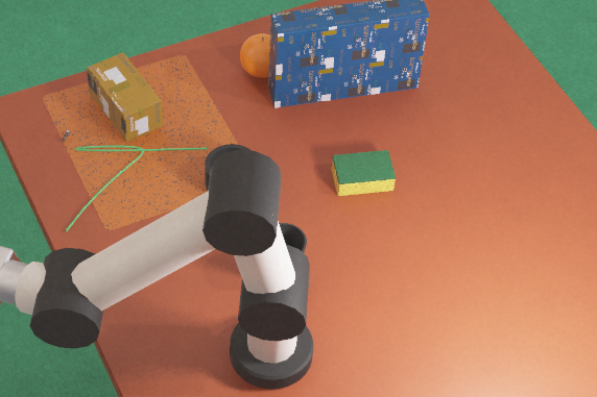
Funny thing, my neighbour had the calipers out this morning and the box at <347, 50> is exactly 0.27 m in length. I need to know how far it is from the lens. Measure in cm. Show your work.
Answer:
True size = 27.0 cm (given)
Edges: (269, 61), (425, 40)
Apparent size = √((425 - 269)² + (61 - 40)²) = 157 px
Focal length ≈ 1390 px
Depth = focal length × true size / apparent size = 1390 × 27.0 / 157 = 239.0 cm
